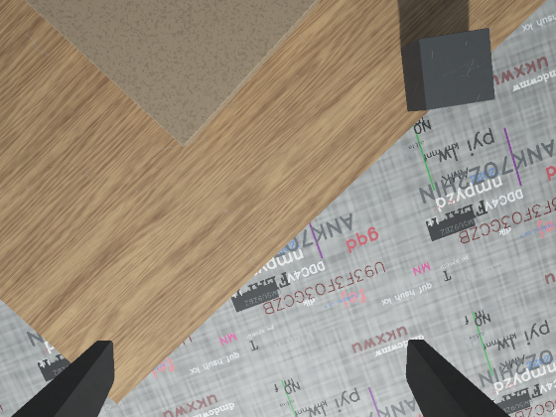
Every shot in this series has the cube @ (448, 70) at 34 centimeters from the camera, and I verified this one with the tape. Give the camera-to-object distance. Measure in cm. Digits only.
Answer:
34
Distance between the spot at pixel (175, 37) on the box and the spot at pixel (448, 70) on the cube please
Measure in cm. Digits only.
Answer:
16.5
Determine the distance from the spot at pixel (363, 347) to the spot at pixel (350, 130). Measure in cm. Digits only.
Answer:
15.9
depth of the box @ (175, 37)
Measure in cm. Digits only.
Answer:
33.2
